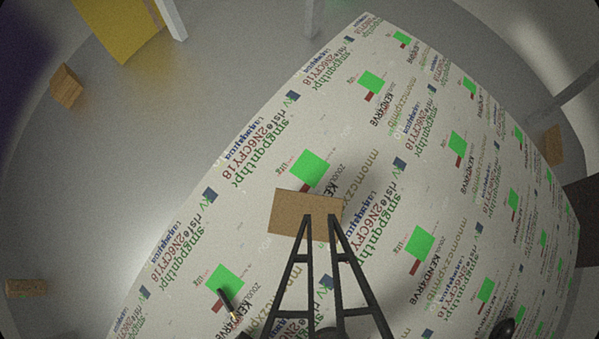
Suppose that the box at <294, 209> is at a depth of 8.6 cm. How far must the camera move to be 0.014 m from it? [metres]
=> 0.072 m
